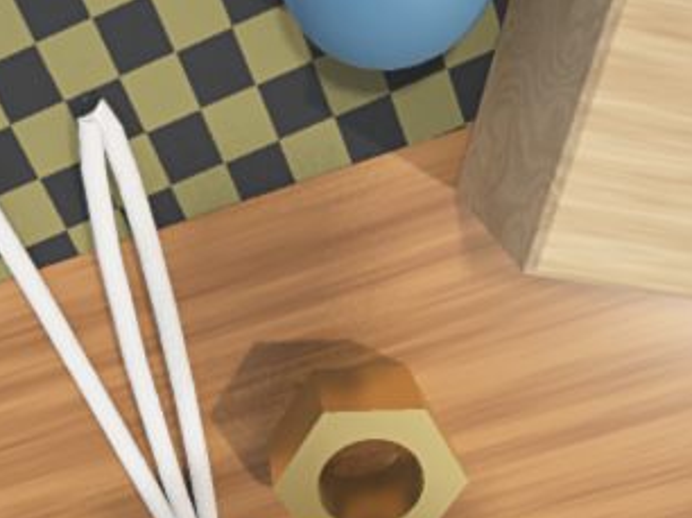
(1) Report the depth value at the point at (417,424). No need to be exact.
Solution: It's about 20 centimetres away.
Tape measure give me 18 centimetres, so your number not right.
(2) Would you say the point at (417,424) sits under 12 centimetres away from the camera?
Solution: no
